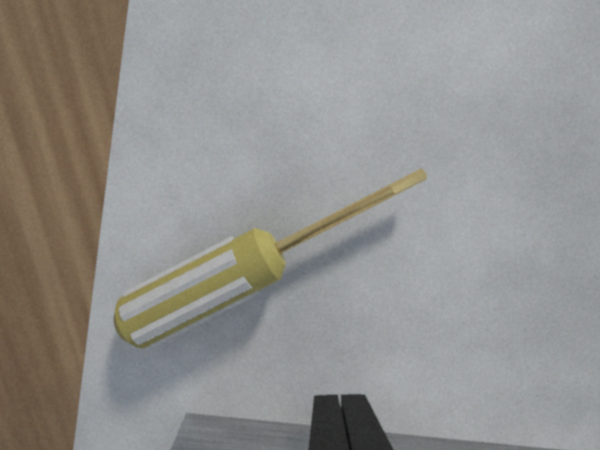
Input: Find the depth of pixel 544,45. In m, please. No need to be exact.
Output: 0.11 metres
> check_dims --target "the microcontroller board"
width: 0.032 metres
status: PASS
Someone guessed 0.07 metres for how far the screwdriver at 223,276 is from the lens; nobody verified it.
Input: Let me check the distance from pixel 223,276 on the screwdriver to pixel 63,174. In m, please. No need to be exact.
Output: 0.06 metres
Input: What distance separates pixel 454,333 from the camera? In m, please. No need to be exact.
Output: 0.12 metres
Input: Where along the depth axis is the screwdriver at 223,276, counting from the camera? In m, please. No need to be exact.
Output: 0.1 metres
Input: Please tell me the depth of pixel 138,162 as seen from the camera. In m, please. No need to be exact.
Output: 0.11 metres
